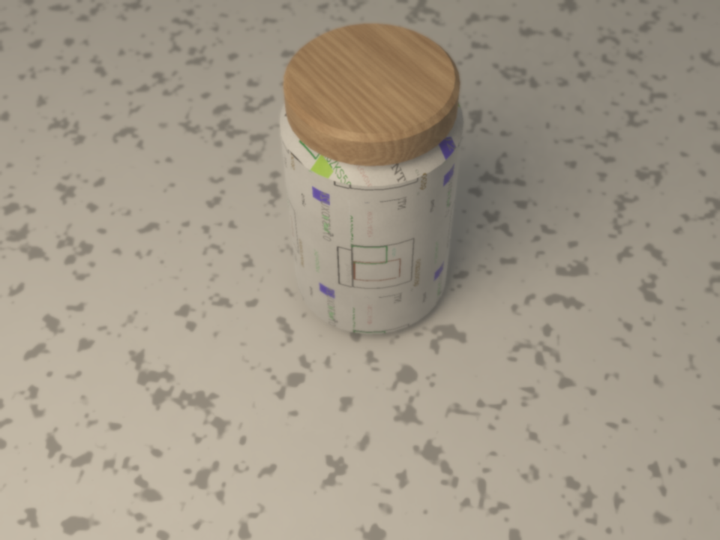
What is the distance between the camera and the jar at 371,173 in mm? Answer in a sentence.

Seen from the camera, the jar at 371,173 lies at a depth of 302 mm.

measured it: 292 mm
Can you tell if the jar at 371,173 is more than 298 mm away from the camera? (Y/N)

N

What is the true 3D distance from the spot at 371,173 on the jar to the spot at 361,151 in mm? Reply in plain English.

Straight-line distance, the spot at 371,173 on the jar to the spot at 361,151: 11 mm.

